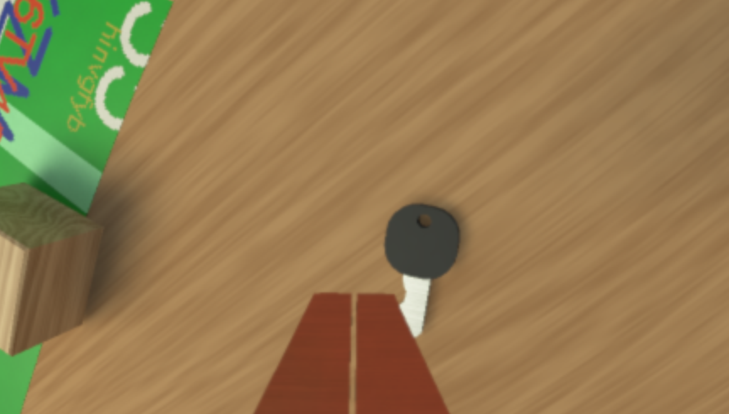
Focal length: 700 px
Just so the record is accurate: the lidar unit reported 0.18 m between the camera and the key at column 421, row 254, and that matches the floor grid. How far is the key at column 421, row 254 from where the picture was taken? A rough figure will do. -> 0.18 m
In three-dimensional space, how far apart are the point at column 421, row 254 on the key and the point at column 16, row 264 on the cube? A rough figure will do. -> Around 0.11 m
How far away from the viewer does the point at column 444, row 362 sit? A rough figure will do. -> Around 0.19 m
